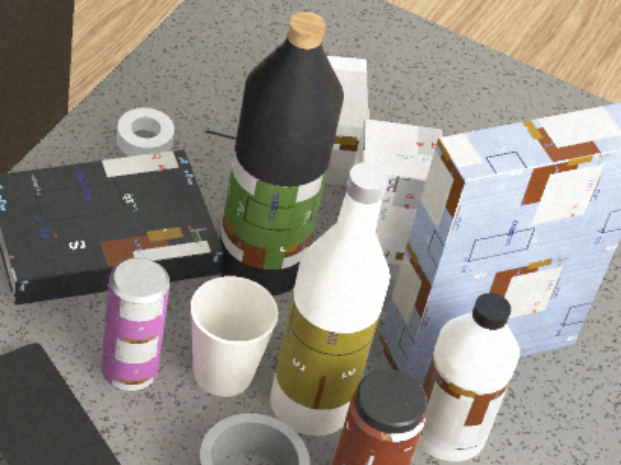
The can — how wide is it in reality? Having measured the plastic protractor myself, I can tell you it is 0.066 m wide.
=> About 0.05 m
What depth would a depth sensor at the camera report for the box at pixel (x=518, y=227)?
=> About 1.42 m
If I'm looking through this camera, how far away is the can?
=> About 1.45 m
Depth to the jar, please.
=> About 1.37 m
